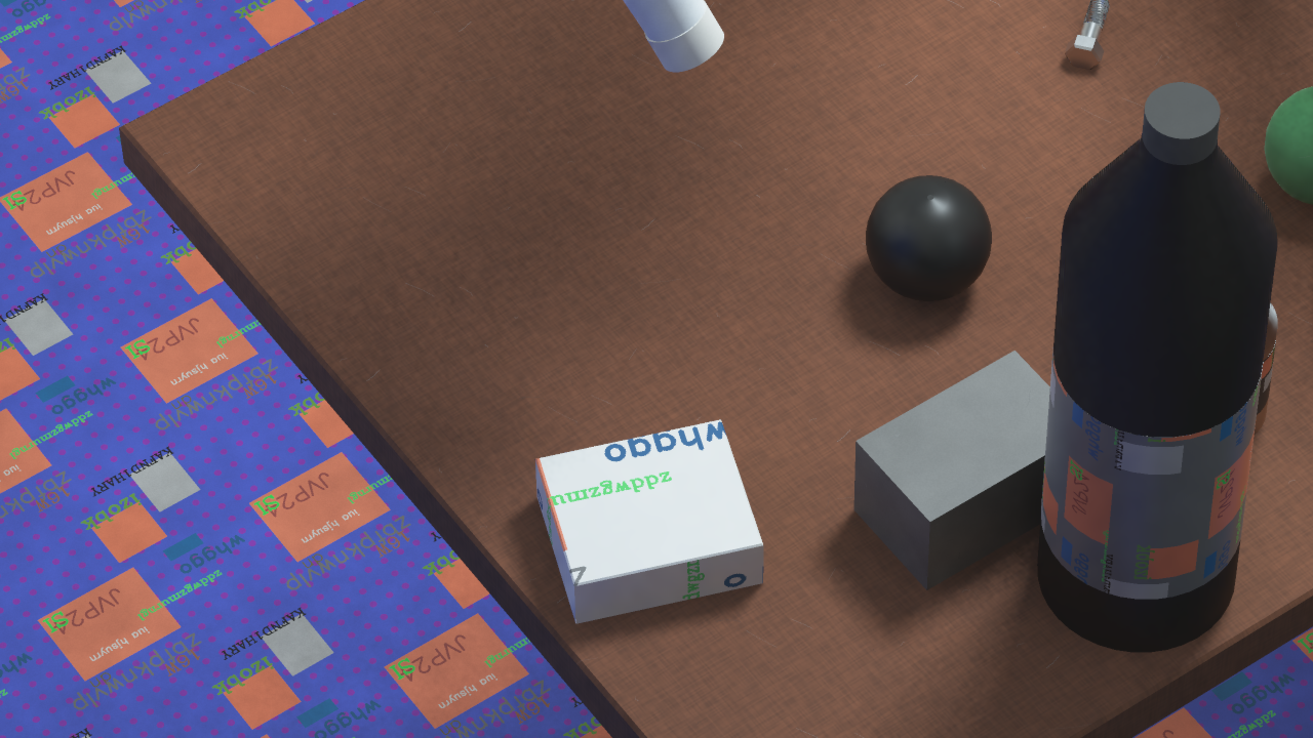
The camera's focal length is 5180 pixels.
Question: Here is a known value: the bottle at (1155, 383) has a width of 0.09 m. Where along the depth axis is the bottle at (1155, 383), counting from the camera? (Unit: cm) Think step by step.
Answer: Physical span ≈ 9.0 cm, as given
Edge pixels: (1053, 354), (1259, 379)
Apparent span = √((1259 − 1053)² + (379 − 354)²) = 208 px
Distance = focal length × physical span ÷ apparent span = 5180 × 9.0 ÷ 208 = 224.1 cm
